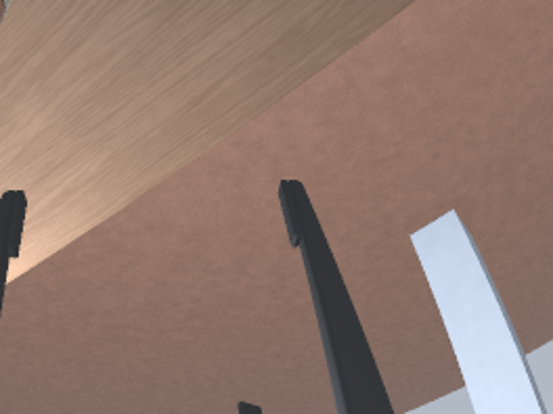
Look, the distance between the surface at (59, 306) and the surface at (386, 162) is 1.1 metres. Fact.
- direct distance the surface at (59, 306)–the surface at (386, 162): 1.1 metres.
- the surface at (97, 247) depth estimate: 1.392 metres.
